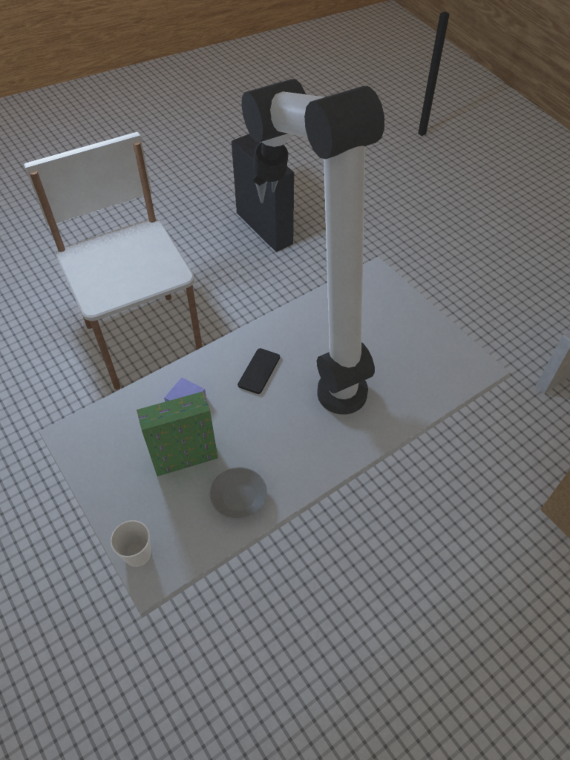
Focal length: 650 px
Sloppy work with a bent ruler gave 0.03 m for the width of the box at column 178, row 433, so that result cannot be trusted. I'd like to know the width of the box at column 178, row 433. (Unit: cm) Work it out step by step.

Distance from the camera ≈ 154.4 cm
Opposite edges: (146, 443), (211, 424)
Size in pixels = sqrt((211 - 146)^2 + (443 - 424)^2) = 68 px
Physical size = distance from the camera * size in pixels / focal length = 154.4 * 68 / 650 = 16.2 cm
